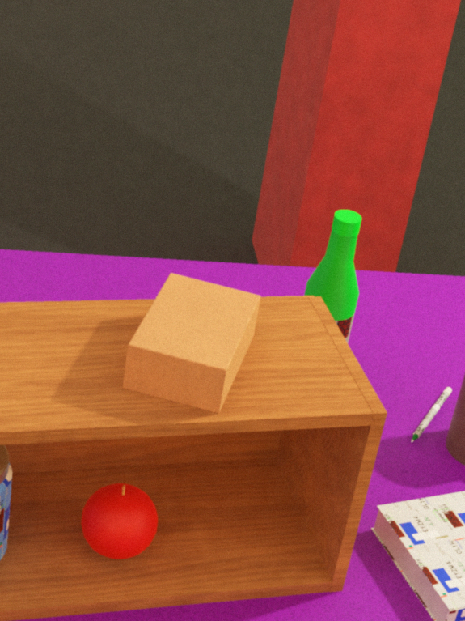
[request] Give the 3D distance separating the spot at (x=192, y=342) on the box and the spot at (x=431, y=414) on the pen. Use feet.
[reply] 1.6
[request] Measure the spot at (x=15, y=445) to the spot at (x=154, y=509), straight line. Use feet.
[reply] 0.6
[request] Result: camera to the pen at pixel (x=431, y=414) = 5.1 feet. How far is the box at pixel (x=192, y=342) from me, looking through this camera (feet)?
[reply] 3.8
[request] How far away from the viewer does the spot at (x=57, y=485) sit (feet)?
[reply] 4.4
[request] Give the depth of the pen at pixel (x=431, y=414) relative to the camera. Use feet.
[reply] 5.1
